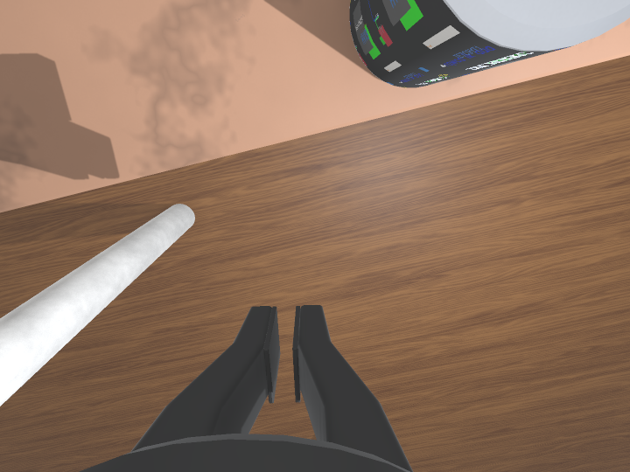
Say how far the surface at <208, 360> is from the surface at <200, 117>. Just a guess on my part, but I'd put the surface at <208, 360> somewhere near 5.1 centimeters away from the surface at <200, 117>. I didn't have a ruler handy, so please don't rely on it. 127.3 centimeters.
